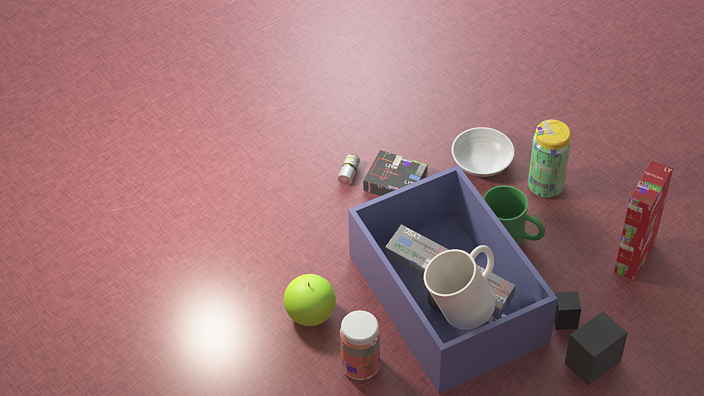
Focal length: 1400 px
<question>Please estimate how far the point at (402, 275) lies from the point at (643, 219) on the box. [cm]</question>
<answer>40 centimetres.</answer>
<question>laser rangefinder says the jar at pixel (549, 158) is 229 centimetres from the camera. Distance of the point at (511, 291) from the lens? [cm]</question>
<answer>215 centimetres.</answer>
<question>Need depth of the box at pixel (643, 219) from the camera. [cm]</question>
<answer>214 centimetres.</answer>
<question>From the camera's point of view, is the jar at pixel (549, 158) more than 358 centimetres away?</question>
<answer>Nope.</answer>
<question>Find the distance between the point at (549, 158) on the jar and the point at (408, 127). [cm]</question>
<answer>30 centimetres.</answer>
